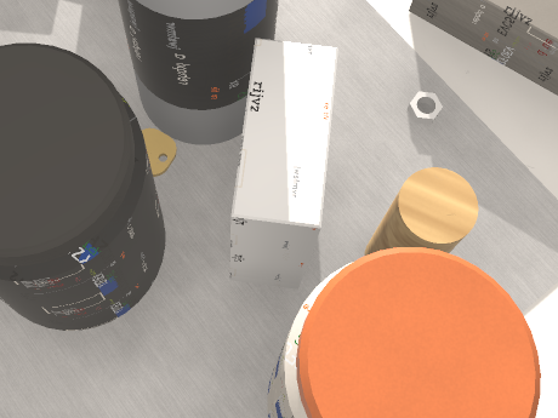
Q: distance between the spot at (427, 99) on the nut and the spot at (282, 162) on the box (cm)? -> About 13.4 cm, straight-line.
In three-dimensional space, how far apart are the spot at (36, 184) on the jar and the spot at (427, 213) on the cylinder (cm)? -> I get 13.1 cm.
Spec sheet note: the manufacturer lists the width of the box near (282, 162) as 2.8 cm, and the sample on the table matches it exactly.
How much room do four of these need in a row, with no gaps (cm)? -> That would be 11.2 cm.
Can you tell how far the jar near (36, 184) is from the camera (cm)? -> It's 25.2 cm away.
